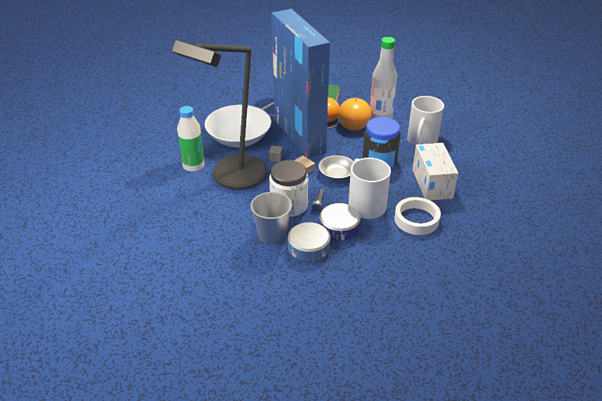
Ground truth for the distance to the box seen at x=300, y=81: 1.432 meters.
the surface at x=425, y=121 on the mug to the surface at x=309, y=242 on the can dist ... 0.465 meters
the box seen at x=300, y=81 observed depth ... 1.432 meters
